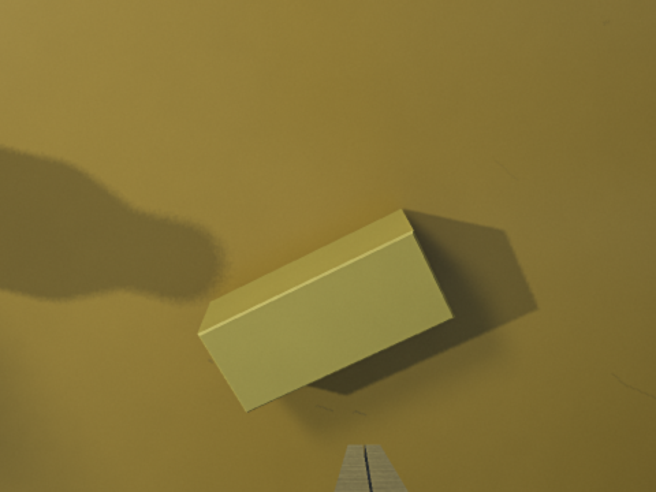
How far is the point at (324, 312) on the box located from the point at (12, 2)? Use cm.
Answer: Around 15.4 centimeters.
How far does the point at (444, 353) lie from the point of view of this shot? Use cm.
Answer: Around 26.2 centimeters.
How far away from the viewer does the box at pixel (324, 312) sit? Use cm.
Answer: Around 22.1 centimeters.
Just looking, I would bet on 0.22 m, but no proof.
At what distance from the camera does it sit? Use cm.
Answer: Around 22.1 centimeters.
